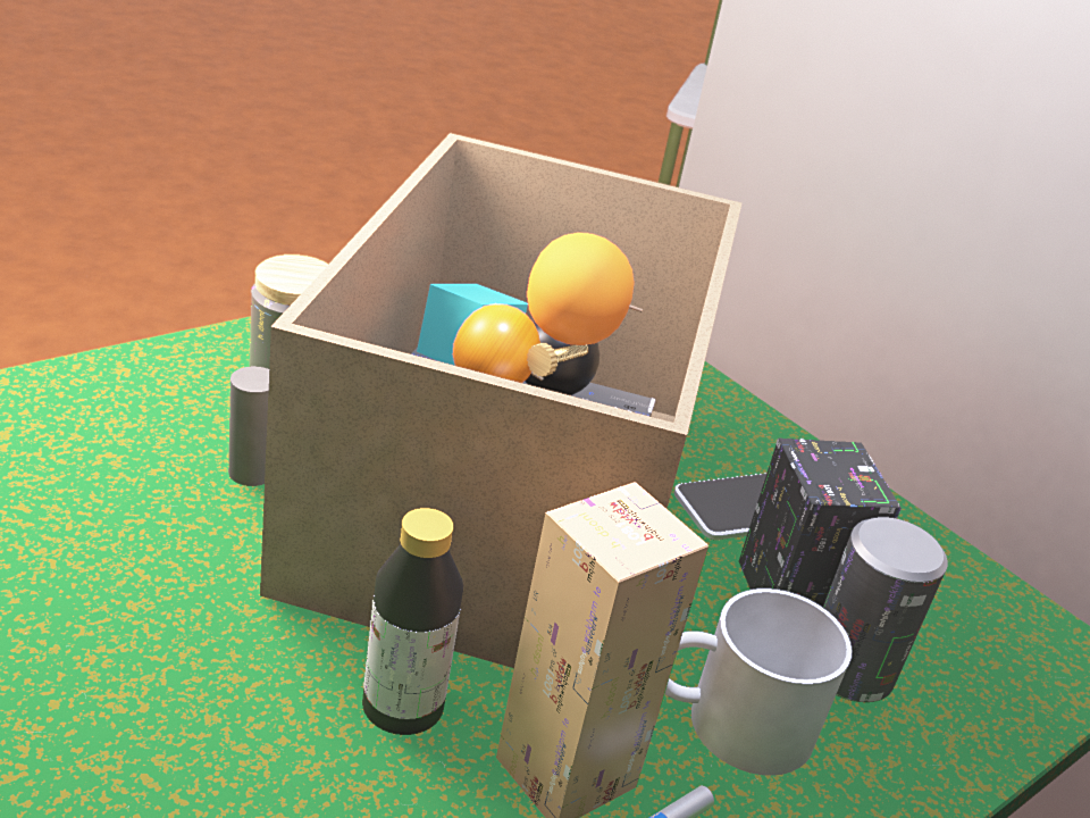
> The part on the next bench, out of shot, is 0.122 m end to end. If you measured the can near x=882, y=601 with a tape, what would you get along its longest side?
0.133 m end to end.
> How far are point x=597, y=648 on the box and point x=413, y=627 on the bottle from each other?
The distance is about 0.128 m.
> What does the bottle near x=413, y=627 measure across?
0.052 m, roughly.
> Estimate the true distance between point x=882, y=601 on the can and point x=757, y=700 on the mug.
Around 0.117 m, point to point.
